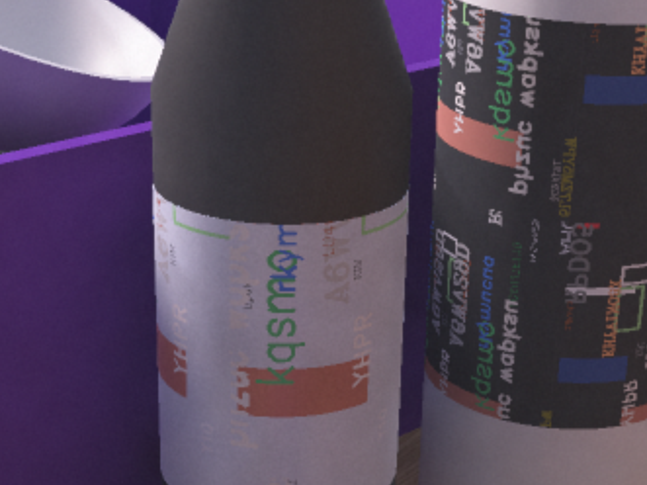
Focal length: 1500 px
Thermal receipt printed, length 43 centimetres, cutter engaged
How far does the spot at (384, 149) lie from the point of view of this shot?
33.2 centimetres

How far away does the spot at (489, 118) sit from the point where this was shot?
38.1 centimetres

